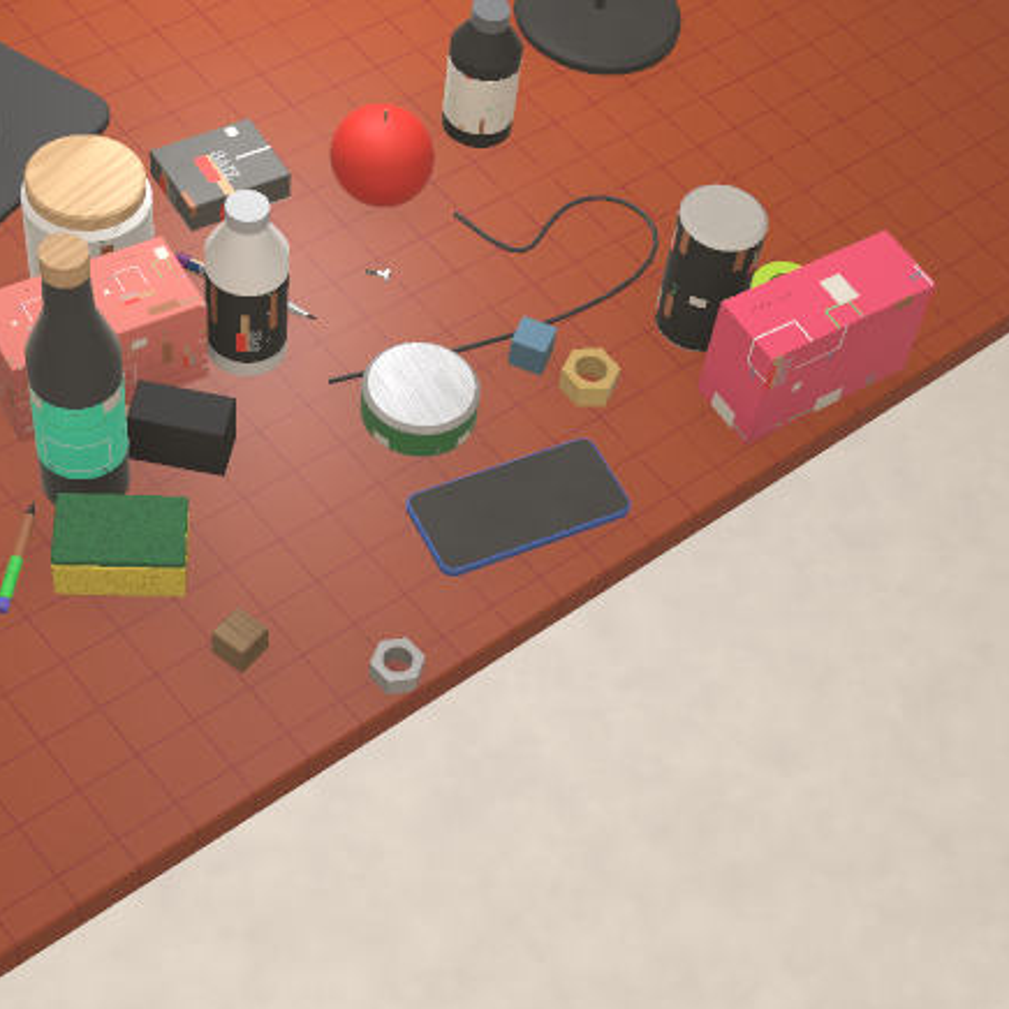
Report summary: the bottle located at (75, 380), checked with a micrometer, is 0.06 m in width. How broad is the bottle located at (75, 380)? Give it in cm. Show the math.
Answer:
Physical size: about 6.0 cm (as stated)
No estimate is needed, so the answer is 6.0 cm.
